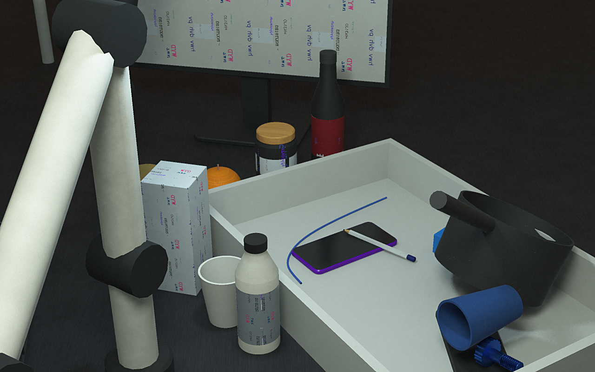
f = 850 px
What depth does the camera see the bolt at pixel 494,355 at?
approximately 106.2 centimeters
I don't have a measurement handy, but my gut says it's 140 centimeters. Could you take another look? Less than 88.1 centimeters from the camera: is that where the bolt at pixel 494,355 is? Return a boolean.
false
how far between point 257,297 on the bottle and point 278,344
approximately 9.3 centimeters
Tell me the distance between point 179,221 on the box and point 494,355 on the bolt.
approximately 45.9 centimeters
